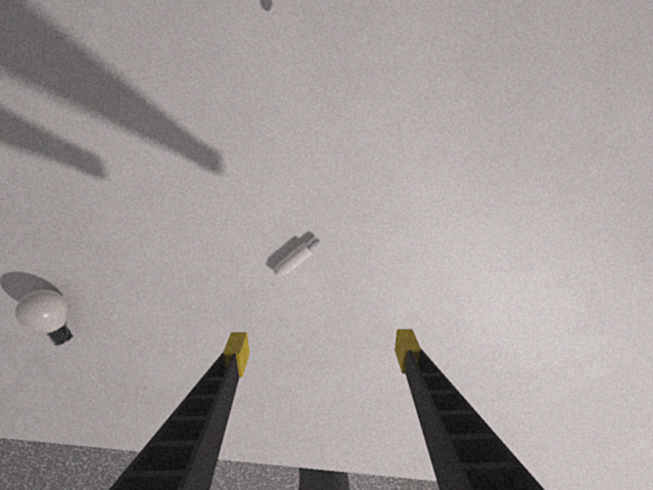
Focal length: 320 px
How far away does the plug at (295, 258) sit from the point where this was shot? About 255 millimeters.
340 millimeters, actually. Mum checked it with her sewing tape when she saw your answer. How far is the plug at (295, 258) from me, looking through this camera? 340 millimeters.
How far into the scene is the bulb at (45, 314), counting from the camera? About 321 millimeters.
